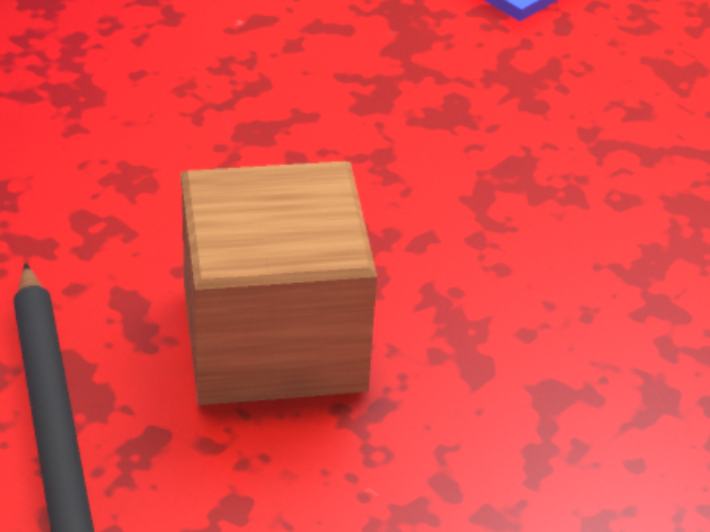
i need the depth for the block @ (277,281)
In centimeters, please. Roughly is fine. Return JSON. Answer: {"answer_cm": 34}
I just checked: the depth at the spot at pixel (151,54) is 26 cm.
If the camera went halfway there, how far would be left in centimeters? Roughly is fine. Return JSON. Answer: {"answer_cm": 13}
